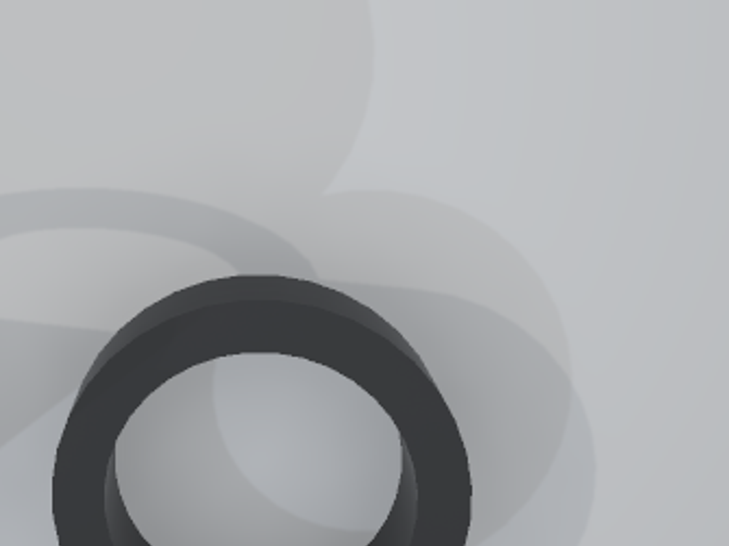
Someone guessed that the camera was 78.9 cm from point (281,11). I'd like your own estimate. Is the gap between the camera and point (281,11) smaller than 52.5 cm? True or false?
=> True
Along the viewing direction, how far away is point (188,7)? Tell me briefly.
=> The range from the camera to point (188,7) is 25.3 cm.
